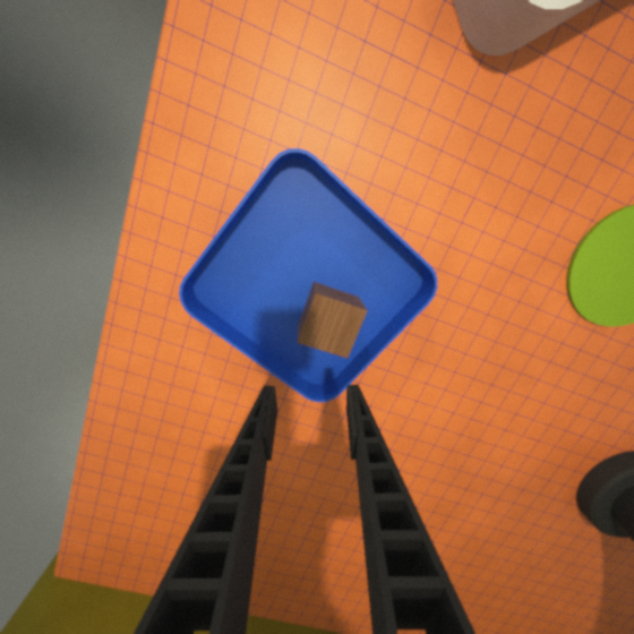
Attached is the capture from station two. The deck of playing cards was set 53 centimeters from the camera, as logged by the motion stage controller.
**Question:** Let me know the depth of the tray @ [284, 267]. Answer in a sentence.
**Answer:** It's 23.7 centimeters away.

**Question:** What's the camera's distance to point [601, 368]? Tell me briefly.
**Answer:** 27.9 centimeters, roughly.

